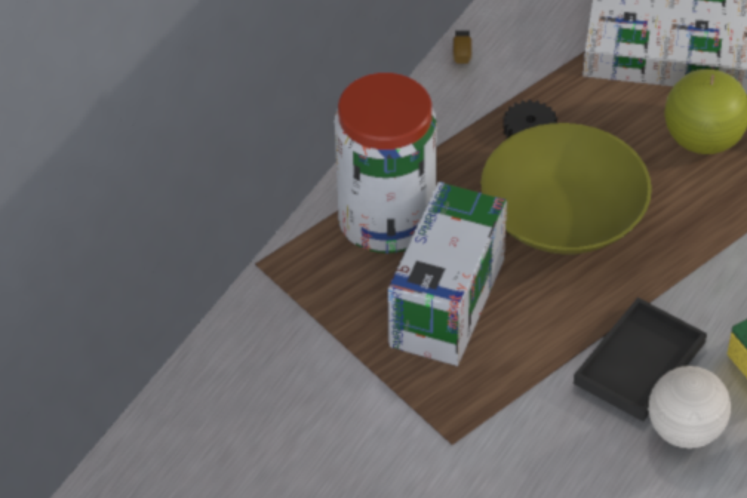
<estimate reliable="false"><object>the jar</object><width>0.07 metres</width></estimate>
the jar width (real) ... 0.08 metres
